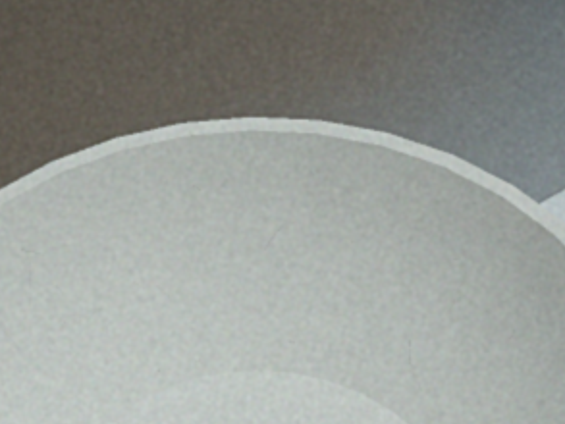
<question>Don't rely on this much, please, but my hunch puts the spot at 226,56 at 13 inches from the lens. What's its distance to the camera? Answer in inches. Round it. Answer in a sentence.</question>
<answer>Measured from the camera, the spot at 226,56 is 17 inches away.</answer>
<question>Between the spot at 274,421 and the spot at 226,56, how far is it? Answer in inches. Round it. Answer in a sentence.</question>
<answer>The Euclidean distance from the spot at 226,56 to the spot at 274,421 measures 4 inches.</answer>
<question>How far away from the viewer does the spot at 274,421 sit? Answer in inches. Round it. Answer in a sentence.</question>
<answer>The z-distance from the camera to the spot at 274,421 is 15 inches.</answer>
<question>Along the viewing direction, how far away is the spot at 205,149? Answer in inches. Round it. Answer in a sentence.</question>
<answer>Seen from the camera, the spot at 205,149 lies at a depth of 15 inches.</answer>
